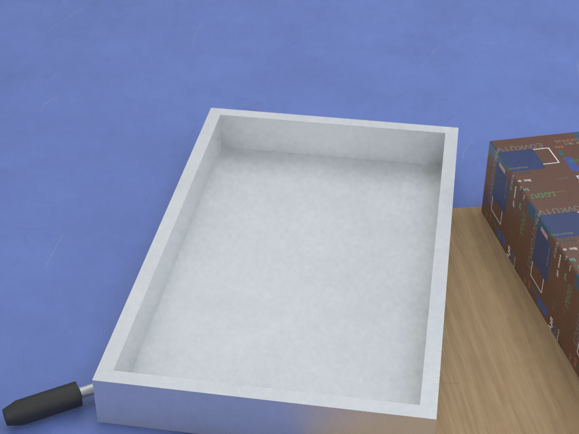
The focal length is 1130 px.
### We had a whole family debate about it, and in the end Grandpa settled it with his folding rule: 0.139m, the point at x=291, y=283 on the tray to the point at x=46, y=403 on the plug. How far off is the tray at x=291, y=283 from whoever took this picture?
0.564m.

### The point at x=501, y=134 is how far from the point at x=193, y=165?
0.197m.

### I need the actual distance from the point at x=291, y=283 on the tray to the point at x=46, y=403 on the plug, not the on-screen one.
0.139m.

